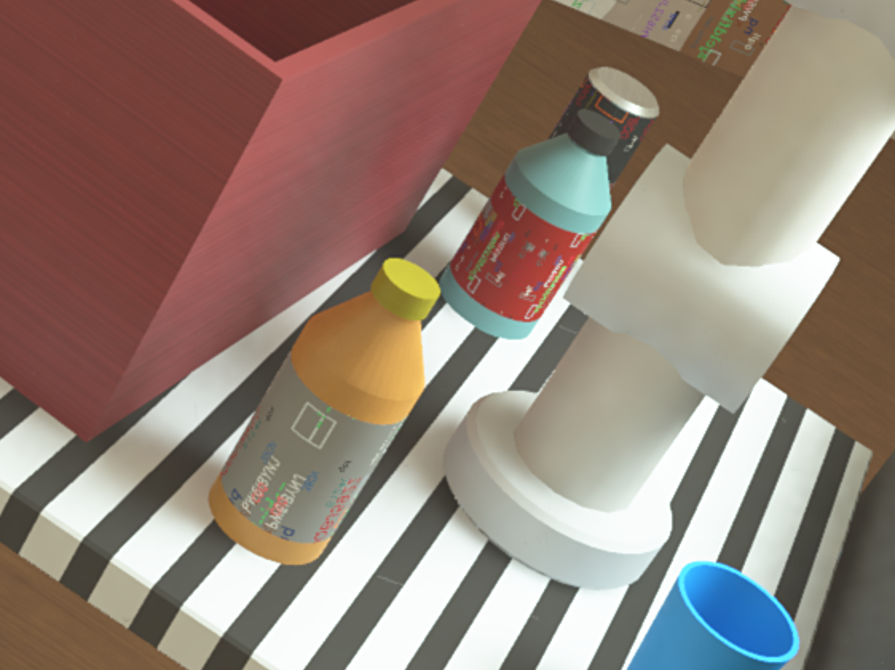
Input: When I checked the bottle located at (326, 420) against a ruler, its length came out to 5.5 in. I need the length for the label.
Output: I'll go with the given 5.5 in.
